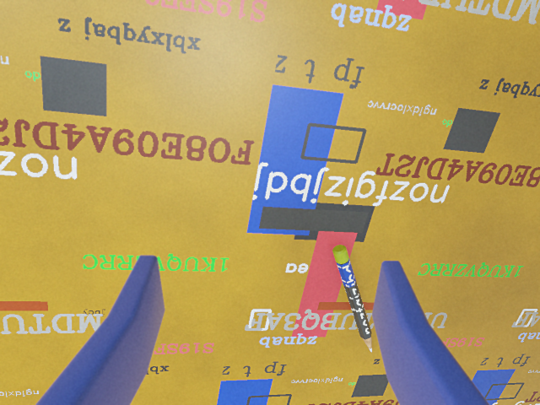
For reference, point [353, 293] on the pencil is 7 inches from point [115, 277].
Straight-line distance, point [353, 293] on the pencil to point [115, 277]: 7 inches.
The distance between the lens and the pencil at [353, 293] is 14 inches.
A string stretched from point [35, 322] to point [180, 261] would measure 4 inches.
